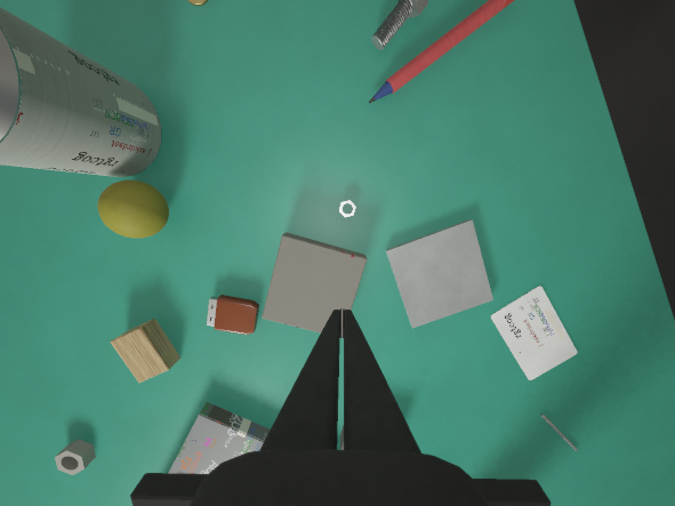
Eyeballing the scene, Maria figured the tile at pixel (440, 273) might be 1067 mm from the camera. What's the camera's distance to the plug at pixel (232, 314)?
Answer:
about 246 mm
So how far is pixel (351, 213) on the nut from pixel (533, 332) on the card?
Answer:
about 212 mm
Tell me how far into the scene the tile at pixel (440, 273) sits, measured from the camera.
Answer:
about 245 mm
